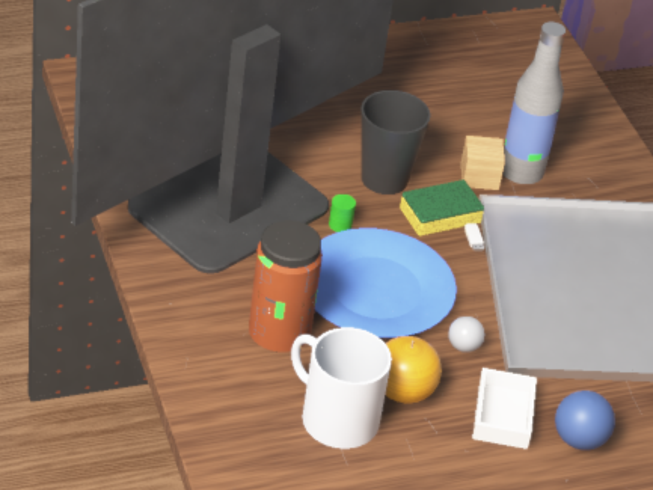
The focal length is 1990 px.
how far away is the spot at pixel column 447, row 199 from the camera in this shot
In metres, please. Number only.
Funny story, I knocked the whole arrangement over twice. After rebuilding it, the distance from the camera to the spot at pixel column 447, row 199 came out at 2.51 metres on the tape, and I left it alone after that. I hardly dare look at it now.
2.51
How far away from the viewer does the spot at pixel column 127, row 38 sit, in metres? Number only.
2.16
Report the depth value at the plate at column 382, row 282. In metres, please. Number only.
2.42
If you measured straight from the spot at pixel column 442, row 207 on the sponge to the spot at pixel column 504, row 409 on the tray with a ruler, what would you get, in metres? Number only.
0.32
